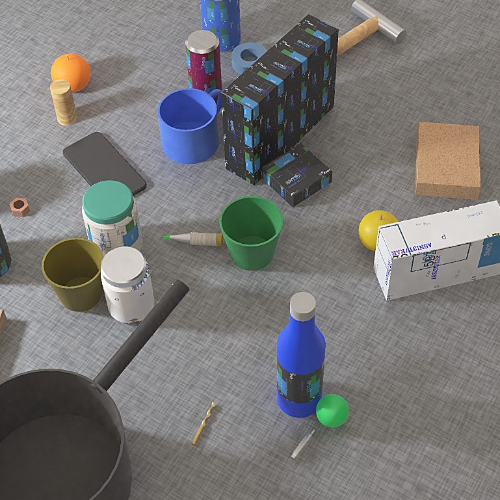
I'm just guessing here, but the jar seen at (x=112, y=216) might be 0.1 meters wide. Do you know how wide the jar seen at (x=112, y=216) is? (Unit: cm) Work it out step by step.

Distance ≈ 146.2 cm
Edges: (84, 222), (137, 214)
Size in the image = √((137 − 84)² + (222 − 214)²) = 54 px
Focal length ≈ 1050 px
Physical size = distance × size in the image ÷ focal length = 146.2 × 54 ÷ 1050 = 7.5 cm
